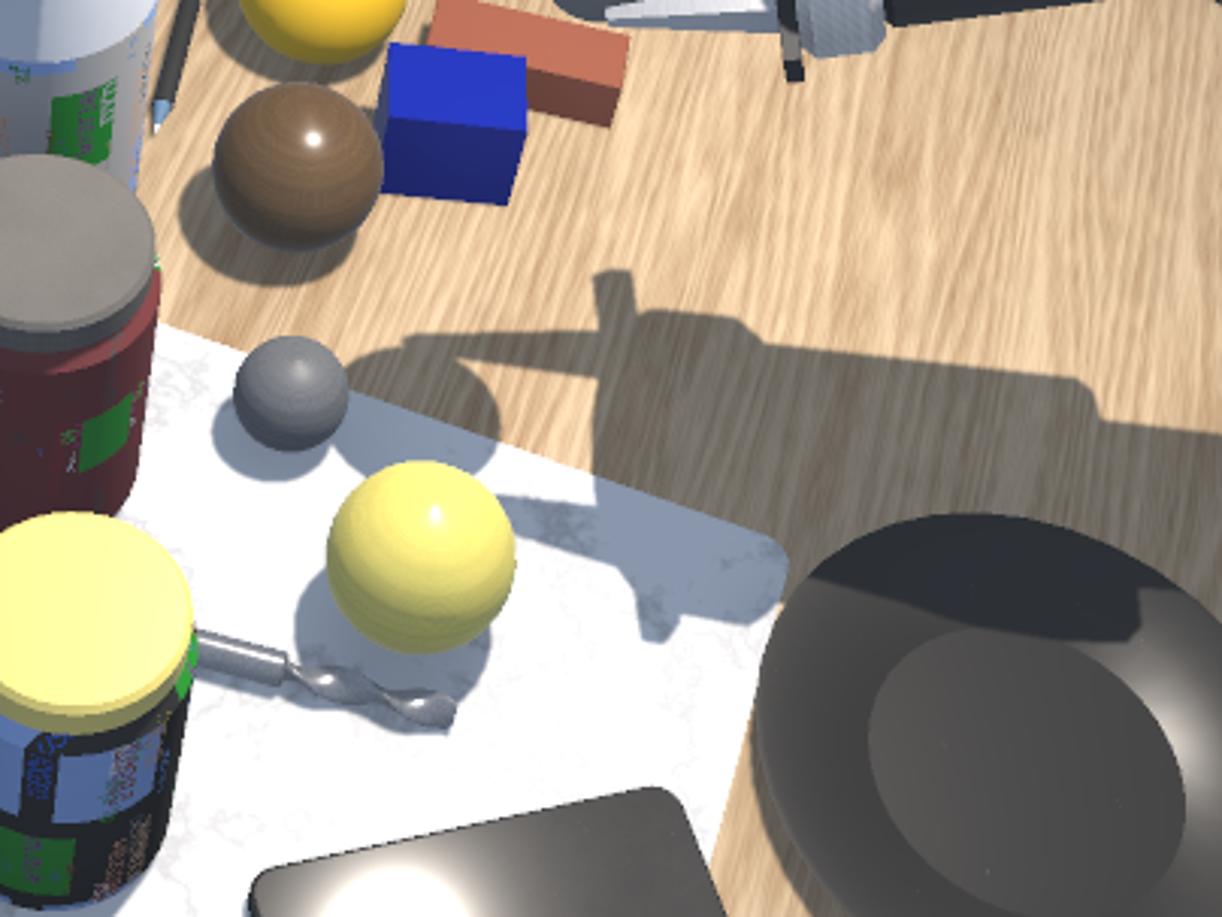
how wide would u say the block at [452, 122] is 60 mm
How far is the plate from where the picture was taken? 964 mm
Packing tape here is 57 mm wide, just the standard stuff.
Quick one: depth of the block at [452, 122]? 1071 mm
